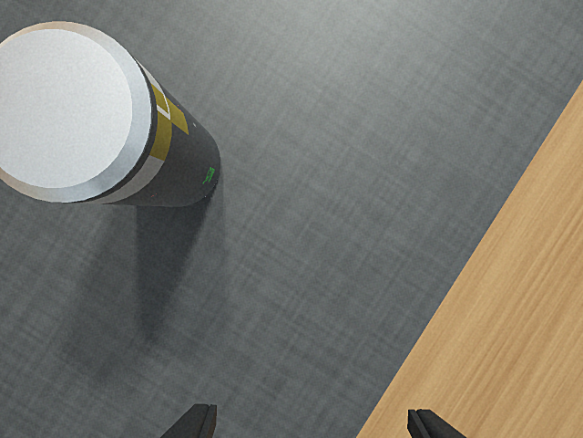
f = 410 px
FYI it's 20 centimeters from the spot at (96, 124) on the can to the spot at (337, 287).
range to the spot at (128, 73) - 13.4 centimeters
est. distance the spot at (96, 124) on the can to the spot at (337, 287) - 20 centimeters
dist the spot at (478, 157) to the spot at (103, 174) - 25 centimeters
